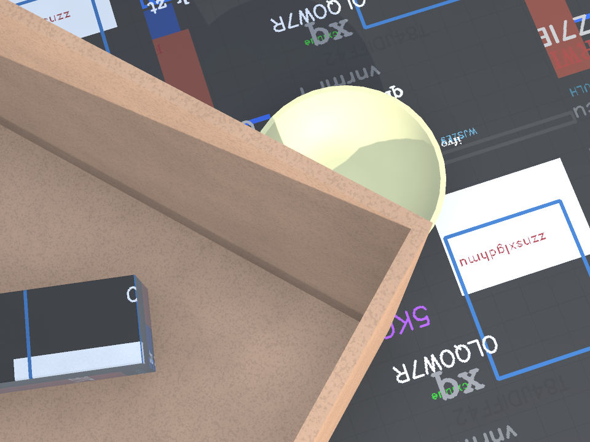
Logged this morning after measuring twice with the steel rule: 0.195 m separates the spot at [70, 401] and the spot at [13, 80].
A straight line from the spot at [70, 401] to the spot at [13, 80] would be 0.195 m long.
